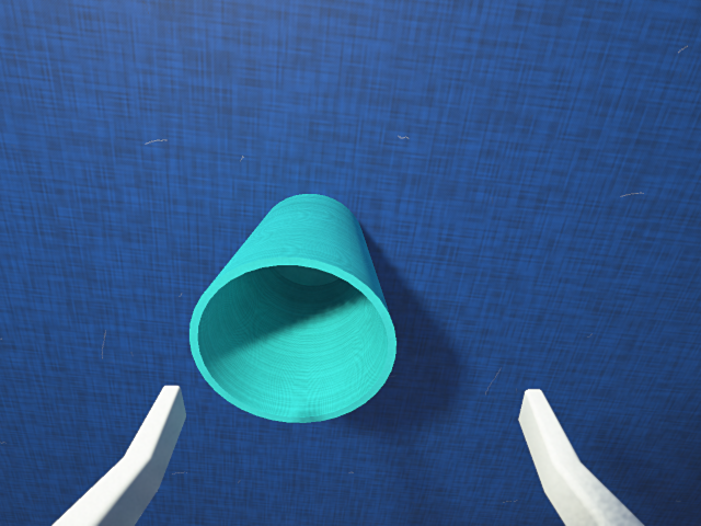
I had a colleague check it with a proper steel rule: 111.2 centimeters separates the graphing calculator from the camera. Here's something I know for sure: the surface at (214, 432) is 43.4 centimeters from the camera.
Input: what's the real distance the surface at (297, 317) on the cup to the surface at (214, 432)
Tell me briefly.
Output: I get 16.8 centimeters.
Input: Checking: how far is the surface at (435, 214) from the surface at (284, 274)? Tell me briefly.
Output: It comes to 10.8 centimeters.
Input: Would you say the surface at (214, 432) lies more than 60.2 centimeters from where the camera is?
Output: no
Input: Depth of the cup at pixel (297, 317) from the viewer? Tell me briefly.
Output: The depth is 33.1 centimeters.
